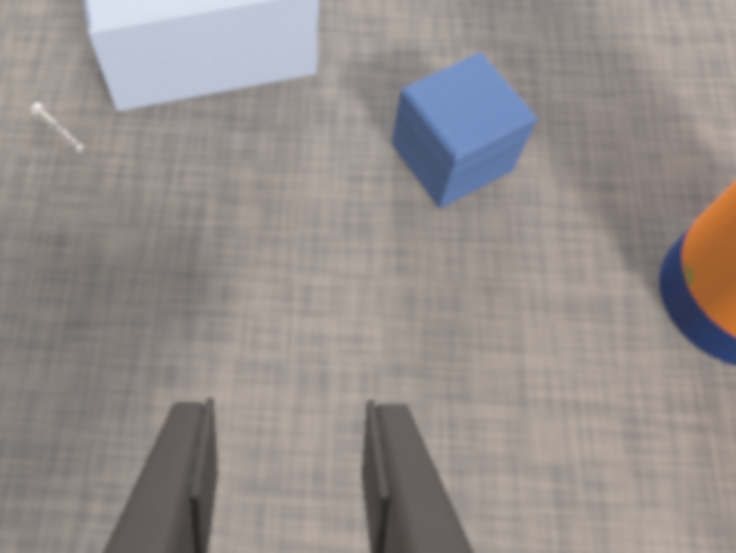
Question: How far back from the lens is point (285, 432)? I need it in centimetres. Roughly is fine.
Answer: 20

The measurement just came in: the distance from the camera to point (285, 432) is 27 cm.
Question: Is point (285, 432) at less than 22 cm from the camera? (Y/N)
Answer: N

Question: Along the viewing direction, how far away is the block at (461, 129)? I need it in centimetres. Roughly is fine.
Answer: 29

